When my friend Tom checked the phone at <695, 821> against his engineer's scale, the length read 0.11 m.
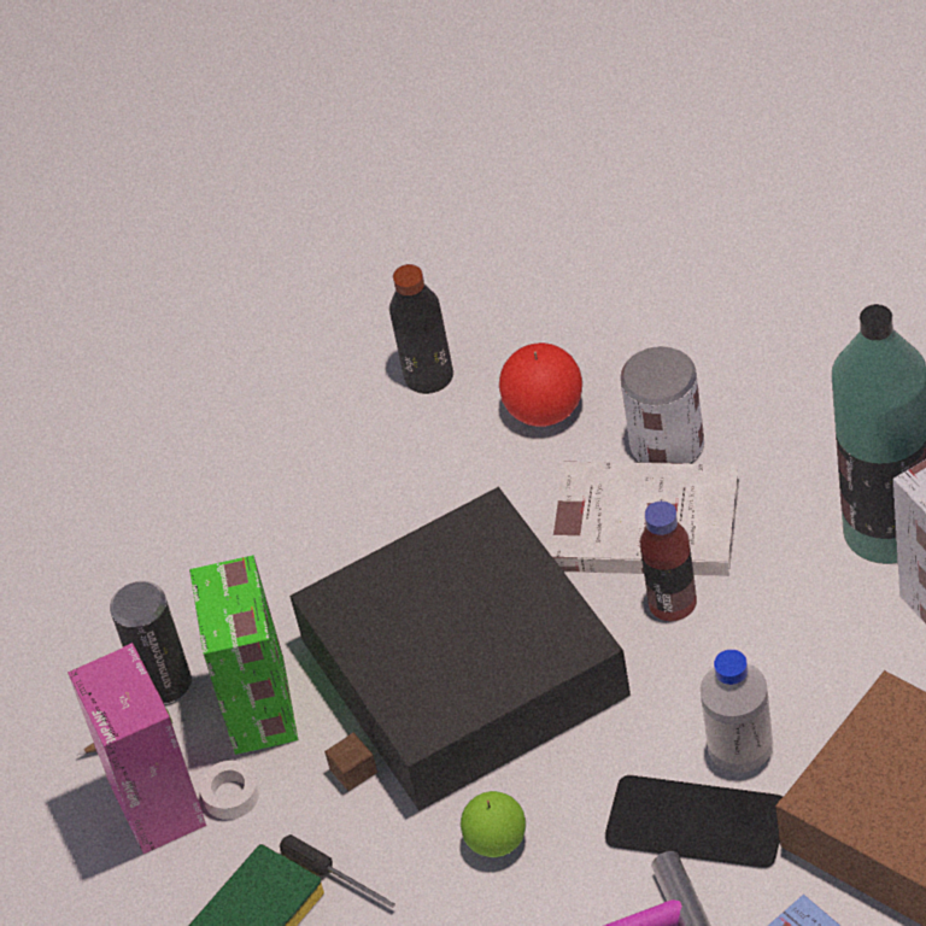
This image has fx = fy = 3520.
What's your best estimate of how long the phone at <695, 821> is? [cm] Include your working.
True size ≈ 11.0 cm, as given
Answer: 11.0 cm
